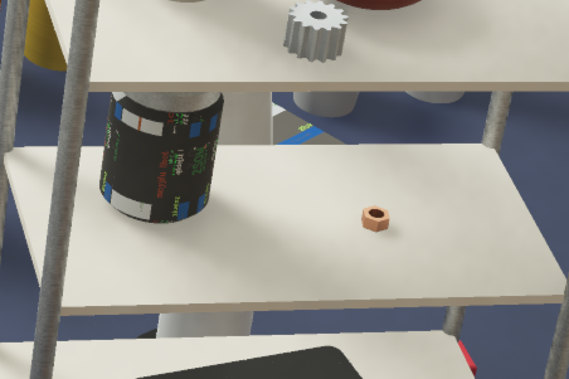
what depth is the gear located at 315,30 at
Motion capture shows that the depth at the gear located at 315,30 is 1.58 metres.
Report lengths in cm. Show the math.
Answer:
Distance ≈ 158.0 cm (from the question)
There's nothing to calculate: the depth is 158.0 cm.
